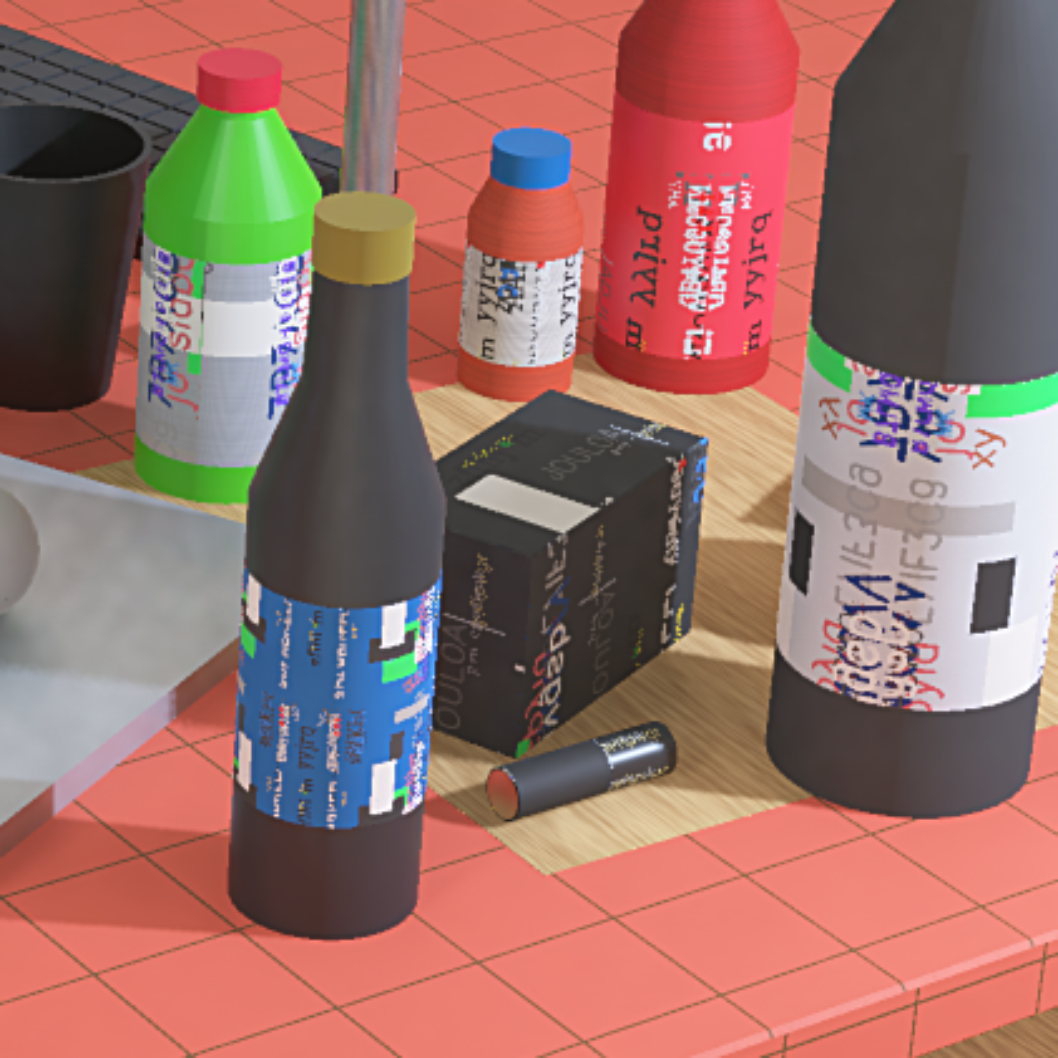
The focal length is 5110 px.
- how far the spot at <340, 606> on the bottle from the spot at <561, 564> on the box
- Roughly 16 cm.
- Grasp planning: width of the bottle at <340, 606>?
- Roughly 6 cm.
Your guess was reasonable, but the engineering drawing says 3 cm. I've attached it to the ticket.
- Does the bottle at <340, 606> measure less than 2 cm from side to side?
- No.
